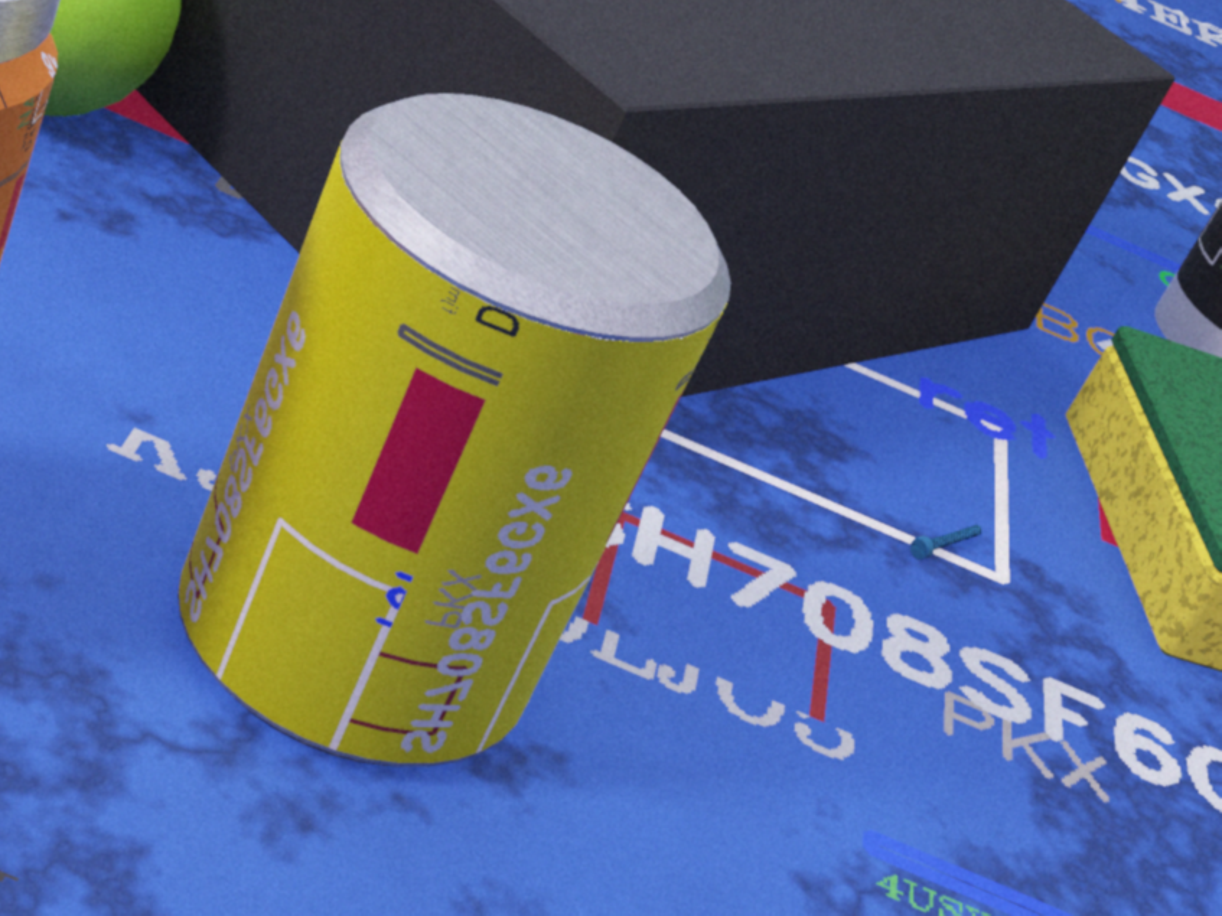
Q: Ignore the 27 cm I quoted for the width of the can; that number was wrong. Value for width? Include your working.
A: Depth ≈ 41.3 cm
Opposite edges: (264, 348), (616, 521)
Apparent span = √((616 - 264)² + (521 - 348)²) = 392 px
Focal length ≈ 2270 px
Actual span = depth · apparent span / focal length = 41.3 · 392 / 2270 = 7.1 cm
